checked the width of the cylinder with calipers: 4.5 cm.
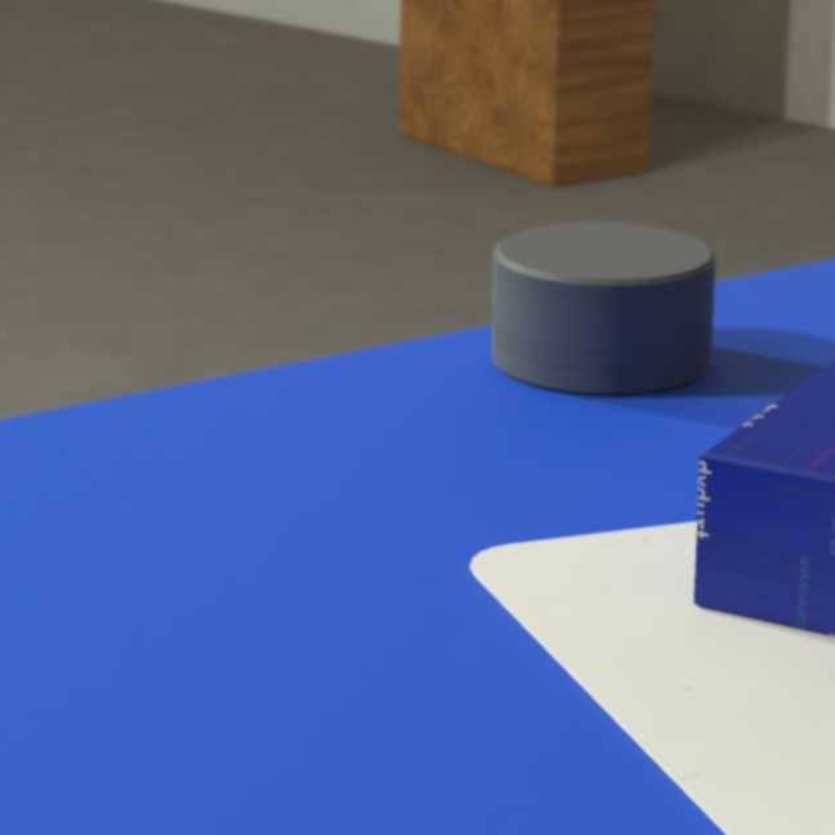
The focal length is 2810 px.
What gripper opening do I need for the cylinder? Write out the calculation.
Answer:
True size = 4.5 cm (given)
There's nothing to calculate: the width is 4.5 cm.
